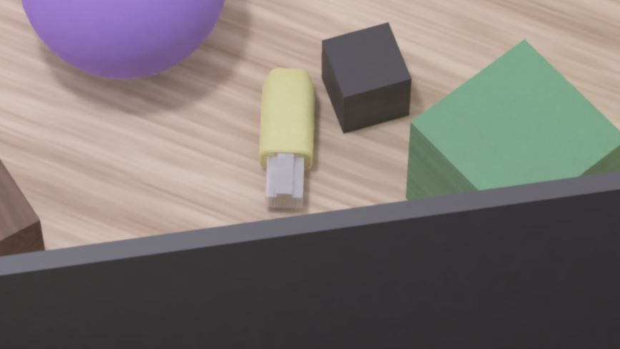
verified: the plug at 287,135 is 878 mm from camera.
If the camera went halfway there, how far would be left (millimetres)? Going by the figure you gave, it's 439 mm.
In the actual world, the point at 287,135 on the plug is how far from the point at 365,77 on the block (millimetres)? 31 mm
